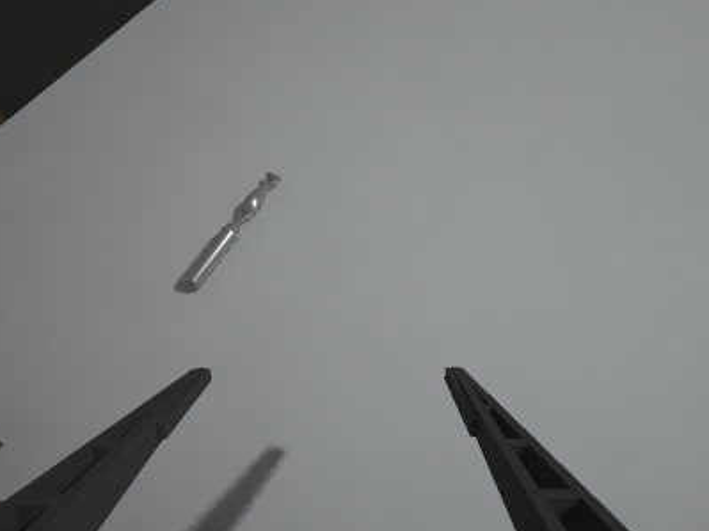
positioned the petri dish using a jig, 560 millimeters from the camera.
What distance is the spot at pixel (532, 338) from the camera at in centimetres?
22.6
